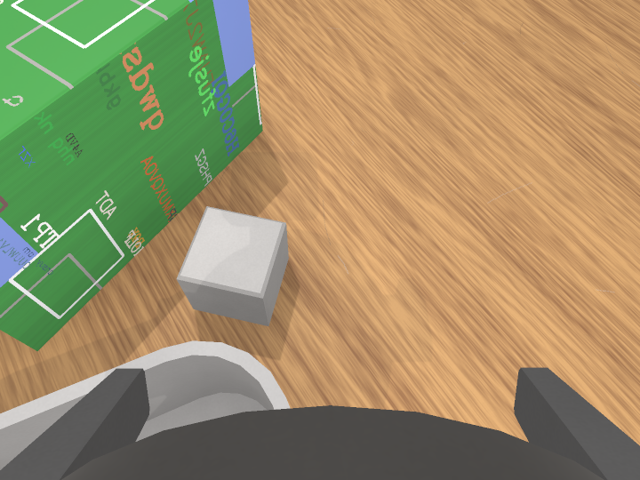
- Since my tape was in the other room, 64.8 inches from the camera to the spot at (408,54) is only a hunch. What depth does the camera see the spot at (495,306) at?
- 8.5 inches
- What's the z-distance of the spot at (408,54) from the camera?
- 11.8 inches
